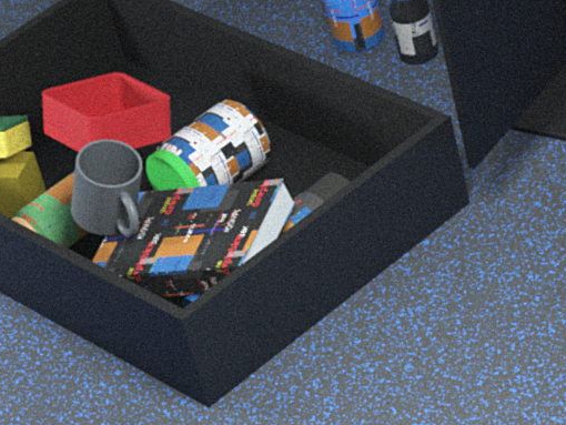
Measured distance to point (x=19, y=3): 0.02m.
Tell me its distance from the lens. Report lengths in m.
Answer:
Roughly 3.6m. The 0.02m figure must have the wrong number or unit.
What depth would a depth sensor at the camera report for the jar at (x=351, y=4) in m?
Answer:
3.3m
